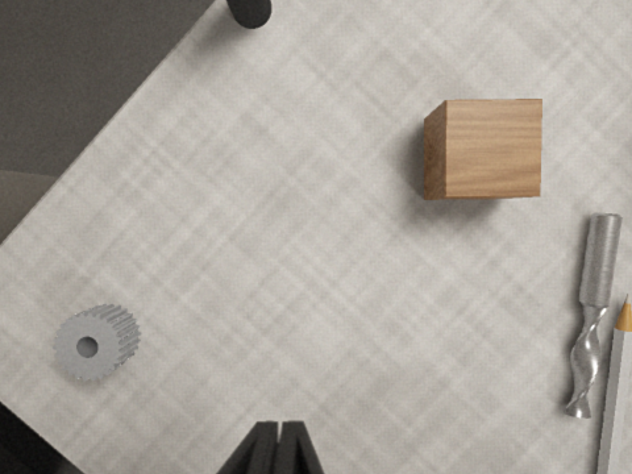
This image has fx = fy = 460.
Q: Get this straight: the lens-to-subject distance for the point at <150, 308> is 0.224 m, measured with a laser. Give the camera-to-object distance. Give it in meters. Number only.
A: 0.224
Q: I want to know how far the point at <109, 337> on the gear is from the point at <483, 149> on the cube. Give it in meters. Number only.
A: 0.175
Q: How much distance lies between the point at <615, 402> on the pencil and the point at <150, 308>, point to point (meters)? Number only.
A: 0.225
